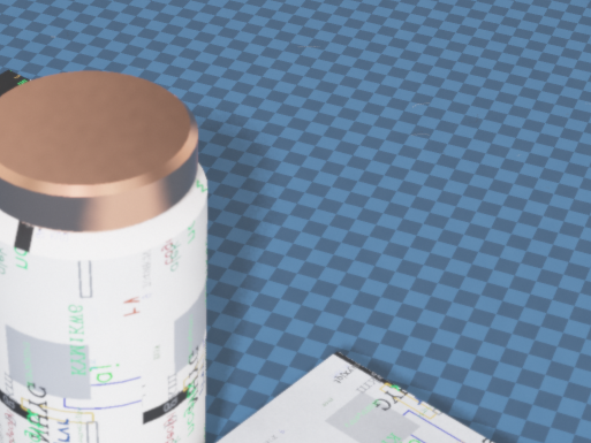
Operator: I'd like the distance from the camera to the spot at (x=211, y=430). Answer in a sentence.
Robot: Along the camera's viewing axis, the spot at (x=211, y=430) is 53.2 centimeters out.
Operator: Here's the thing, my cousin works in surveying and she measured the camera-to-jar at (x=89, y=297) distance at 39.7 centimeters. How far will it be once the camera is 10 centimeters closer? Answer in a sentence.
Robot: That comes to 29.7 centimeters.
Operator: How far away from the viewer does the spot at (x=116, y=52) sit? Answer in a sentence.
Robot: The distance from the camera to the spot at (x=116, y=52) is 69 centimeters.
